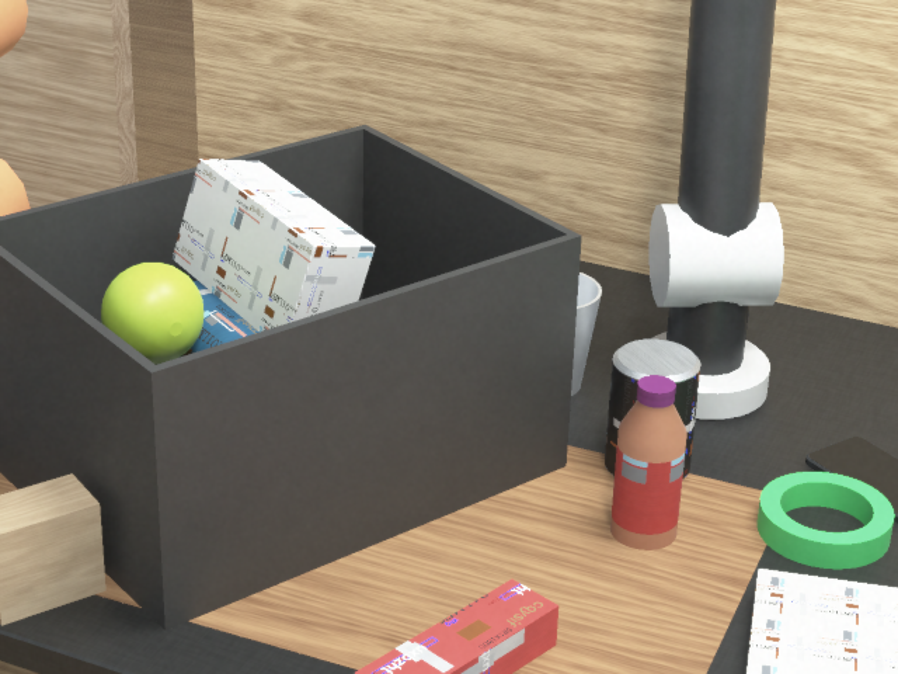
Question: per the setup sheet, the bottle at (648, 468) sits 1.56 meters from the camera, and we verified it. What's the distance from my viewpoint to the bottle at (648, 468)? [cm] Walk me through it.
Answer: Distance = 156.0 cm (as stated)
So the depth is 156.0 cm.
